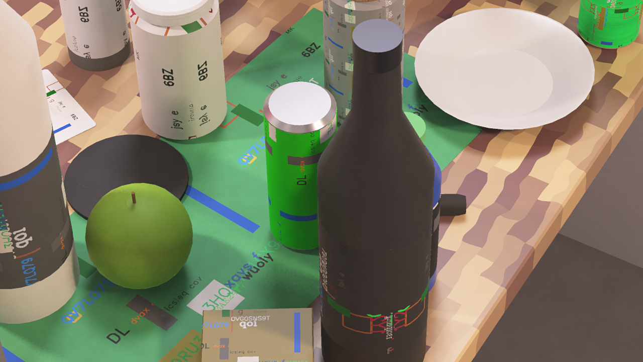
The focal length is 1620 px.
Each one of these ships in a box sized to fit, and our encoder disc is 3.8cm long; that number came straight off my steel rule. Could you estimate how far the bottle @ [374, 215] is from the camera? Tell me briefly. The depth at the bottle @ [374, 215] is 102.3cm.
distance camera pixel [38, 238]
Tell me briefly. The depth of pixel [38, 238] is 114.9cm.
